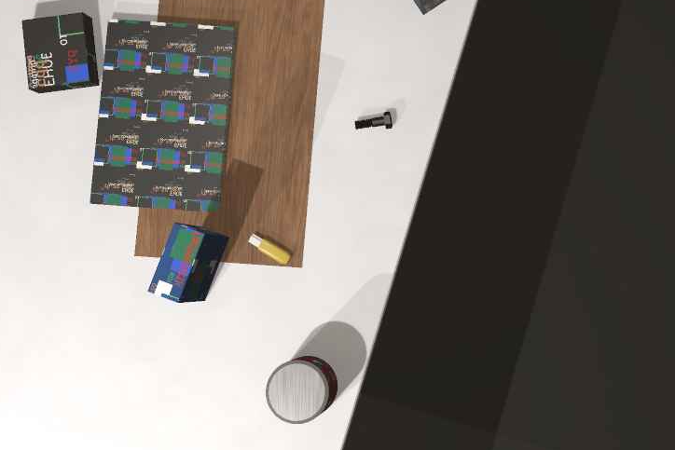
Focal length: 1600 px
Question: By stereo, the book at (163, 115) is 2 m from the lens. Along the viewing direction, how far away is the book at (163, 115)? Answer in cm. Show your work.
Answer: Distance ~ 200.0 cm (as stated)
Answer: 200.0 cm
